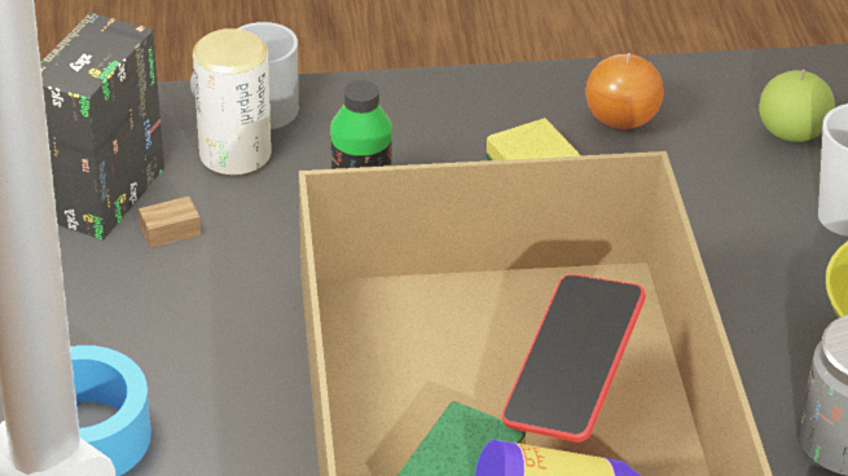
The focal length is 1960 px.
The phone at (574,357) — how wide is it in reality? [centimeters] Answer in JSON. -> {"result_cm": 7}
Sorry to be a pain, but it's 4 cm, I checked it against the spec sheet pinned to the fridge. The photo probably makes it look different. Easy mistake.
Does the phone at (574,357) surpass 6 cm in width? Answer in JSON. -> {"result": false}
